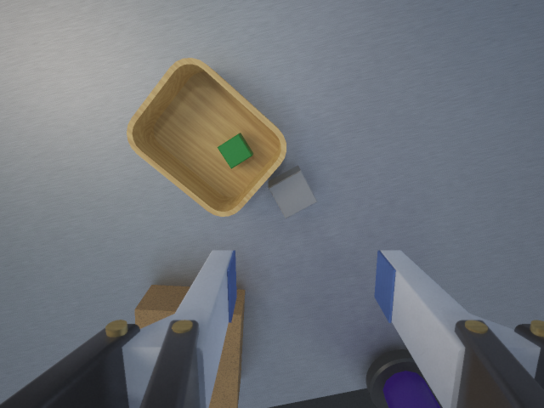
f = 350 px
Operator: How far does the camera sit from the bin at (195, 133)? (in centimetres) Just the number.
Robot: 38.5
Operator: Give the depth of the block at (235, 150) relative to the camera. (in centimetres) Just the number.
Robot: 36.4
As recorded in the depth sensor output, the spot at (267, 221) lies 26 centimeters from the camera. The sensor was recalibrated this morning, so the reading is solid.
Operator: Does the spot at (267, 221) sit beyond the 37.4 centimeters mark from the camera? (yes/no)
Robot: No.
